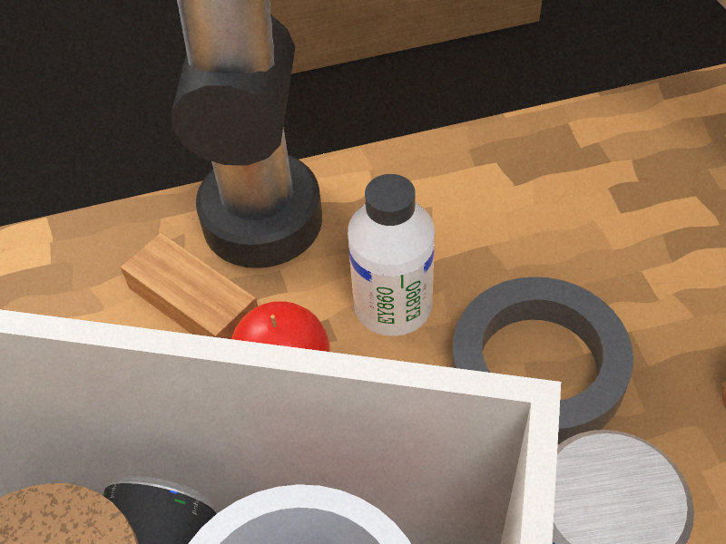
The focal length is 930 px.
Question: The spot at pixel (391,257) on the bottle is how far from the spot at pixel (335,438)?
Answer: about 18.2 centimetres

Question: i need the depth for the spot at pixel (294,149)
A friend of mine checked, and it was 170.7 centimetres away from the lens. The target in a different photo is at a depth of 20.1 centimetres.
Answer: 170.7 centimetres

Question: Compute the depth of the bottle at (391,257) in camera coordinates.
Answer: about 53.9 centimetres

